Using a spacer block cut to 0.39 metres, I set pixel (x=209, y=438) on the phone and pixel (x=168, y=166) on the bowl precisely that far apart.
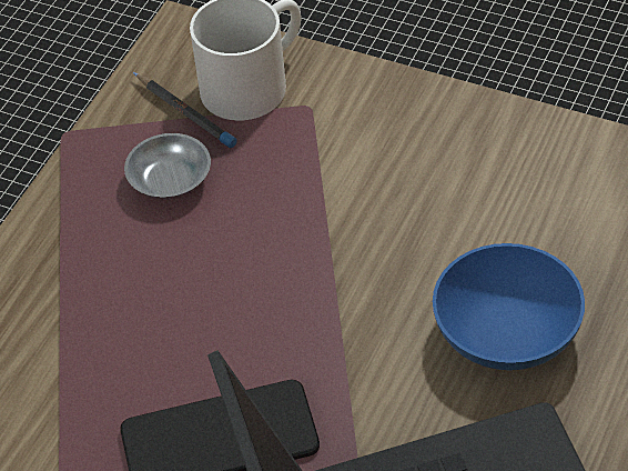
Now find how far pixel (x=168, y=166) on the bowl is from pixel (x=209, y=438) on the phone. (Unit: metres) 0.39 metres.
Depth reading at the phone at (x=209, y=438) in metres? Roughly 1.74 metres.
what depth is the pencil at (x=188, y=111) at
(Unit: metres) Roughly 2.04 metres.
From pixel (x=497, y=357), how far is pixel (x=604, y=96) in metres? Roughly 1.5 metres.
